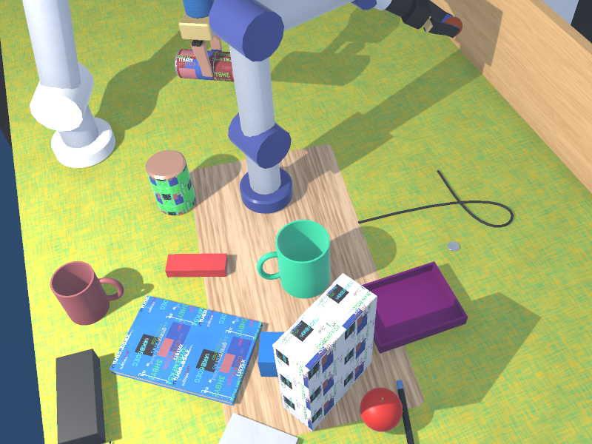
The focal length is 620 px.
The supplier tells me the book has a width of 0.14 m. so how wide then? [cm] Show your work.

Real size ≈ 14.0 cm (your figure)
There's nothing to calculate: the width is 14.0 cm.
